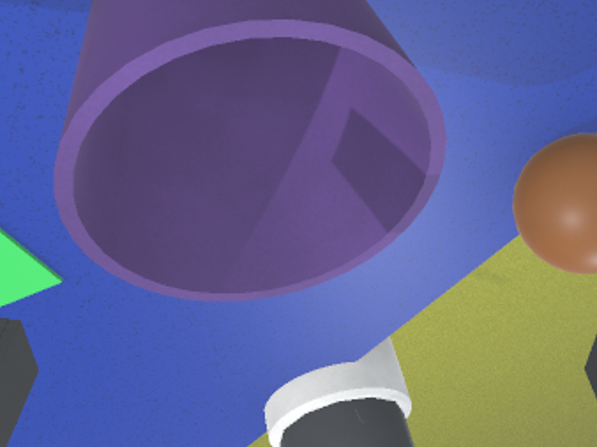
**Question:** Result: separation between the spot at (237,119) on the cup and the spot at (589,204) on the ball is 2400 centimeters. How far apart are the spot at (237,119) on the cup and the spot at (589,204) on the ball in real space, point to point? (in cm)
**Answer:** That 2400 centimeters doesn't fit this picture. I'd estimate 13.8 centimeters.

